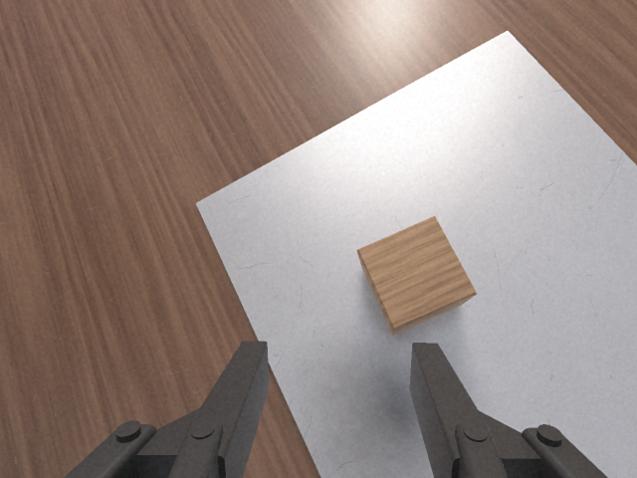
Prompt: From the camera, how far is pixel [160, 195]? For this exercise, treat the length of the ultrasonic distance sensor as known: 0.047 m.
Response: The depth is 0.236 m.

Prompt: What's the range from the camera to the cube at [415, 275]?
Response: 0.156 m from the camera.

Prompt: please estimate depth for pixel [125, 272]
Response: 0.225 m.

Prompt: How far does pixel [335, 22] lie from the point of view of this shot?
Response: Depth: 0.253 m.

